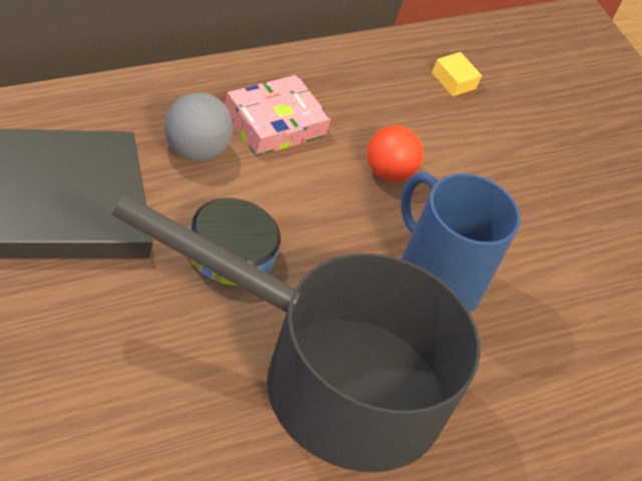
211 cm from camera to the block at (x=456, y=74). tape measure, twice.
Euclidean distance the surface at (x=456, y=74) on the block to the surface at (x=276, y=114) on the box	30 cm
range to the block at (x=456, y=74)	211 cm
